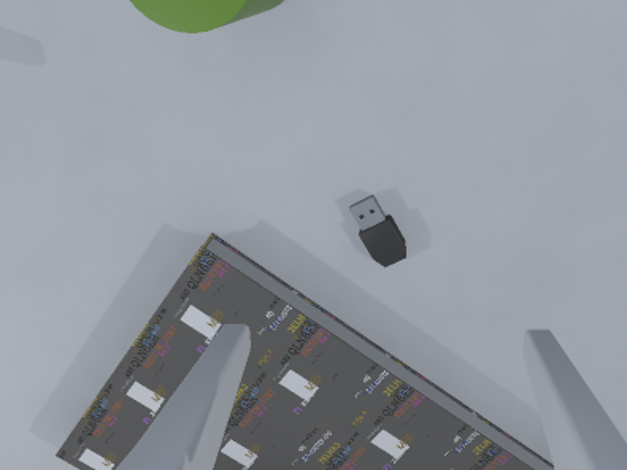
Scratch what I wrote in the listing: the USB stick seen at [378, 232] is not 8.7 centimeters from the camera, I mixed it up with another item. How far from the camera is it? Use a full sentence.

The USB stick seen at [378, 232] sits 28.5 centimeters from the camera.

